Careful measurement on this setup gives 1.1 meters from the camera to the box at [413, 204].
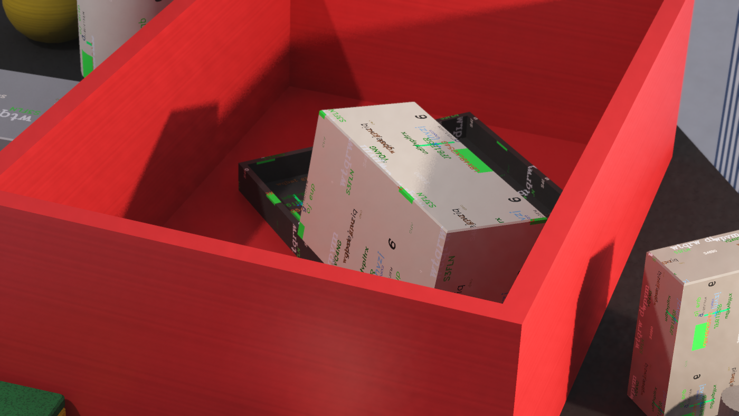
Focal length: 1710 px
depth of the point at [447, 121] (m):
1.406
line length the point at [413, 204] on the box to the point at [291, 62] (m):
0.42
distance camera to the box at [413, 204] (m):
1.1
